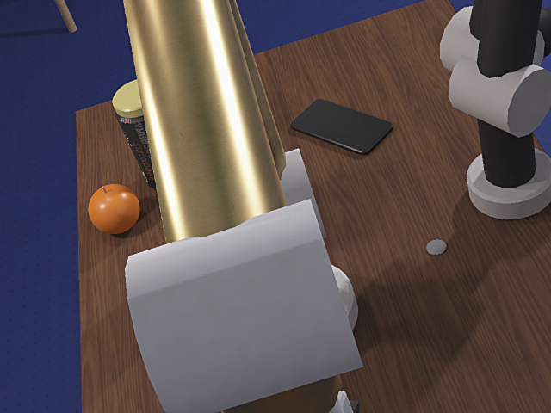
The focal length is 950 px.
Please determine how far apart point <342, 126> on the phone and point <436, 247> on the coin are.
About 273 millimeters.
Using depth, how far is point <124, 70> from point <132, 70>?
About 30 millimeters.
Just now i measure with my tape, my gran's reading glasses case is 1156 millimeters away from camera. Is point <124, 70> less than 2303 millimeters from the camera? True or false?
False.
